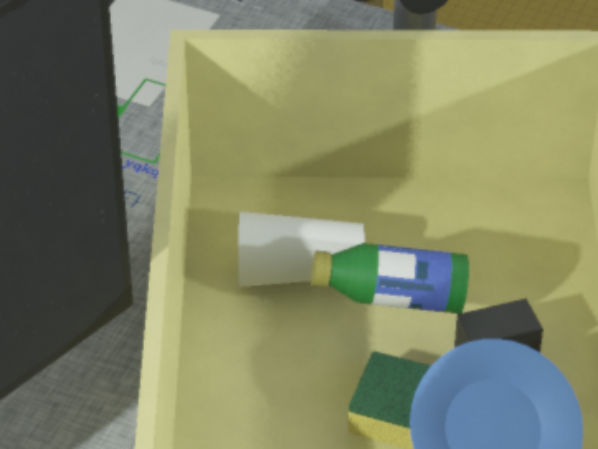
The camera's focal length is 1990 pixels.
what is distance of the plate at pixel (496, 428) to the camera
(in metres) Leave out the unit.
1.61
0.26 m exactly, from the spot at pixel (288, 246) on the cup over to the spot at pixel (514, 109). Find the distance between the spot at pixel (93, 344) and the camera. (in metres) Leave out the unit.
1.76
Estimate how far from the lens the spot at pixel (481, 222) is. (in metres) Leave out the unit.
1.87
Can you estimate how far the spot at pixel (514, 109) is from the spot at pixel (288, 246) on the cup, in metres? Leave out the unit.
0.26
